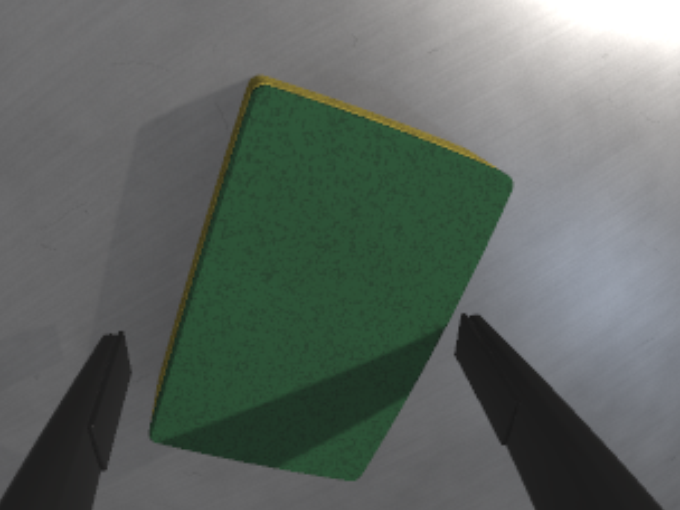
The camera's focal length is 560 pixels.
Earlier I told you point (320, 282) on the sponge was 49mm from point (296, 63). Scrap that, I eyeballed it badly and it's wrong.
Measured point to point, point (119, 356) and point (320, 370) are 54mm apart.
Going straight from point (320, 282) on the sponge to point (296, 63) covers 60mm.
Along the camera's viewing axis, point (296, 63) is 146mm out.
